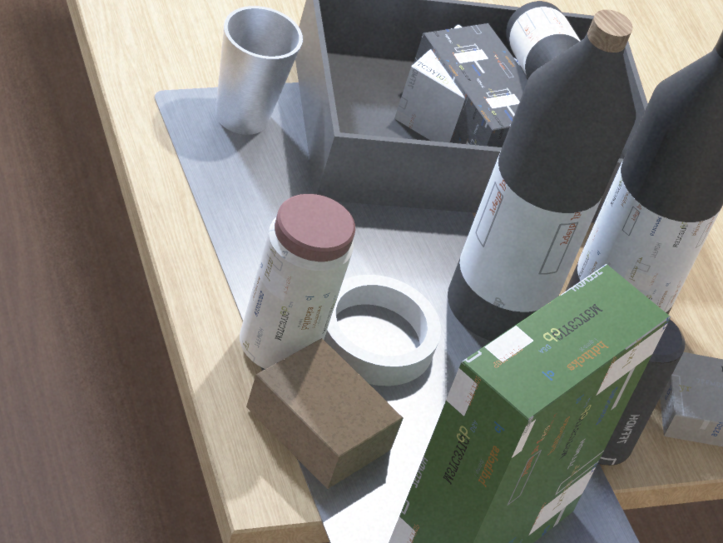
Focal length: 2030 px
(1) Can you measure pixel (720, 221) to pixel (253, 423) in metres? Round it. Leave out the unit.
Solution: 0.5
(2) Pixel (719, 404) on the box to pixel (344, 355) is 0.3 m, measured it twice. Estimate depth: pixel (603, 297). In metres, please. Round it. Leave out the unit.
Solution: 1.4
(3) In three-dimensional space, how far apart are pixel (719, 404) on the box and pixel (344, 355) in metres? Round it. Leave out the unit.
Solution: 0.3
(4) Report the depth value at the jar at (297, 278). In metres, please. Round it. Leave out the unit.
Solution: 1.5
